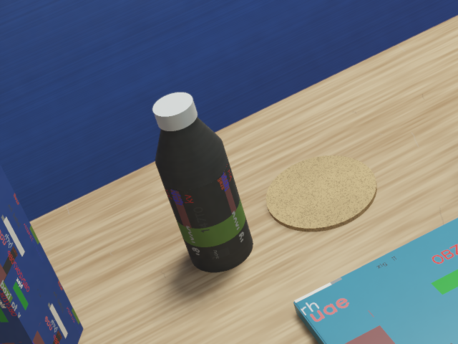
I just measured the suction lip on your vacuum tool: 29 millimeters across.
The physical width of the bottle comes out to 52 millimeters.
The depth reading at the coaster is 730 millimeters.
